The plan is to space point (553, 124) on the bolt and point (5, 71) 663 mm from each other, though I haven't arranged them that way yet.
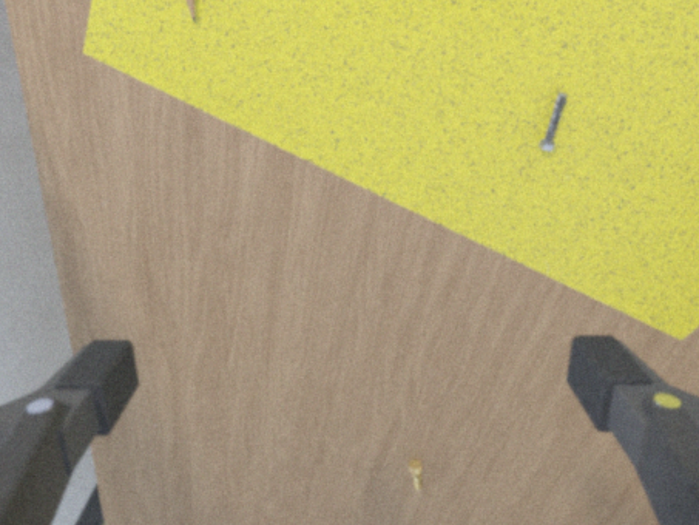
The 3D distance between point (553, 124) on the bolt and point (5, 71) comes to 606 mm.
